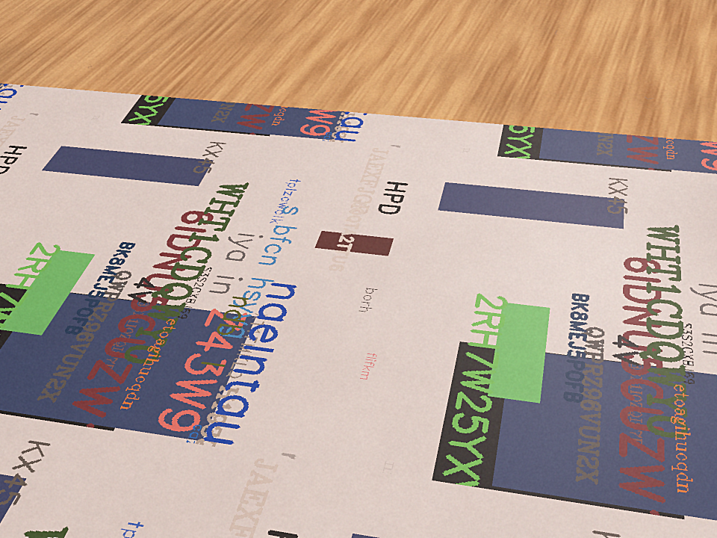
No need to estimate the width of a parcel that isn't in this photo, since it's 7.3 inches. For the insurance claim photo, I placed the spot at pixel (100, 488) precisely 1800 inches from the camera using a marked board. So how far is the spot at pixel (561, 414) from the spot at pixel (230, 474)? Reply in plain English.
2.2 inches or so.
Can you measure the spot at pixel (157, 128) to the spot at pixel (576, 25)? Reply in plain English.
Roughly 5.3 inches.
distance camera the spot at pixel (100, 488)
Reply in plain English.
It looks closer to 6.2 inches, so I'd double-check that 1800 inches.
